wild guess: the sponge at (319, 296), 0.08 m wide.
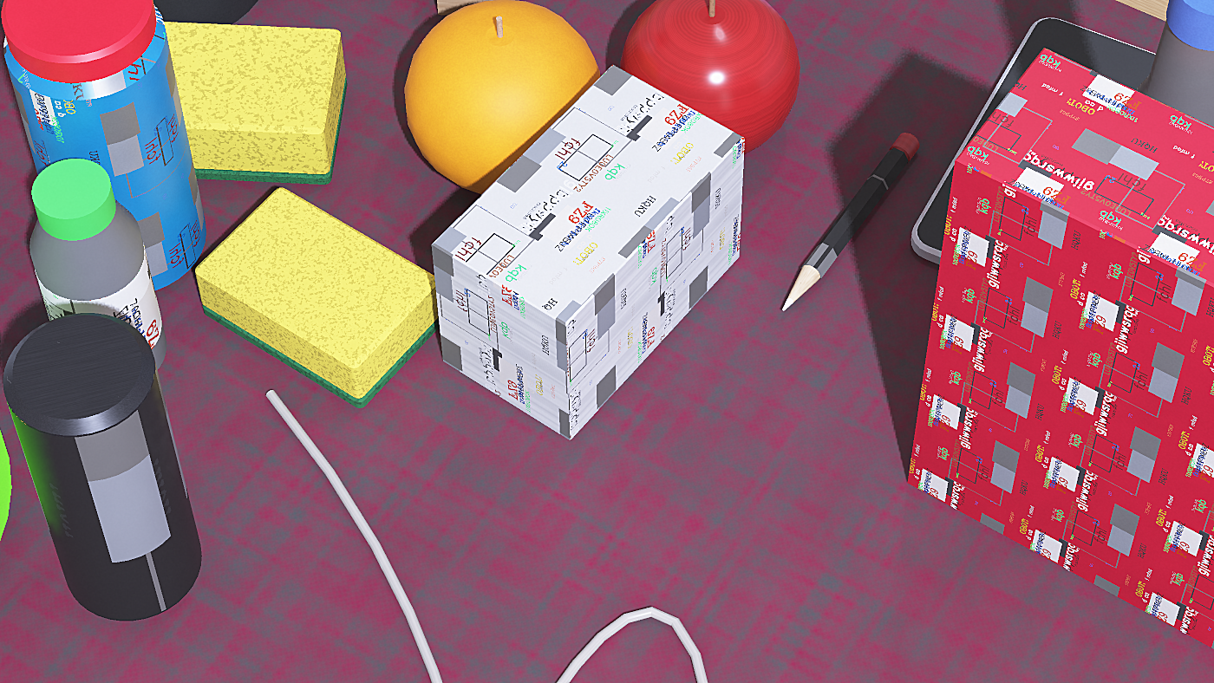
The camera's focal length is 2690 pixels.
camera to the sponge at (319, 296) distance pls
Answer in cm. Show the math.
True size ≈ 6.2 cm
Edges: (279, 359), (358, 231)
Size in the image = √((358 − 279)² + (359 − 231)²) = 150 px
Distance = focal length × true size / size in the image = 2690 × 6.2 / 150 = 111.2 cm
